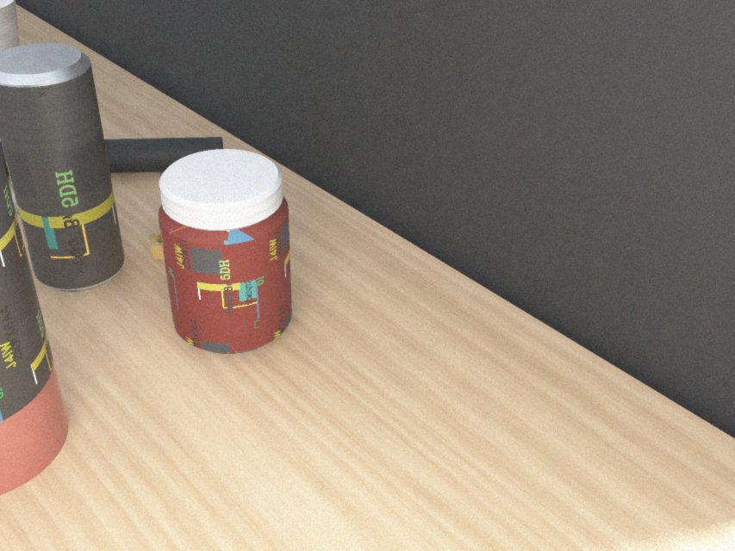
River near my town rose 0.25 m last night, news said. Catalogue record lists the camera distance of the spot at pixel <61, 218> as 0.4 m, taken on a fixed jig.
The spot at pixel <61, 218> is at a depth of 0.4 m.
